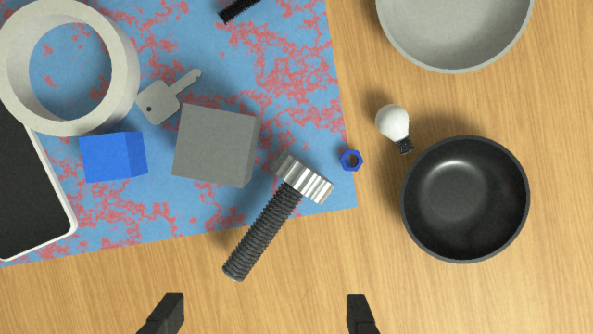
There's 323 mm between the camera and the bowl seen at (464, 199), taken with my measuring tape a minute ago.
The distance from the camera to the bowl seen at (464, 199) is 323 mm.
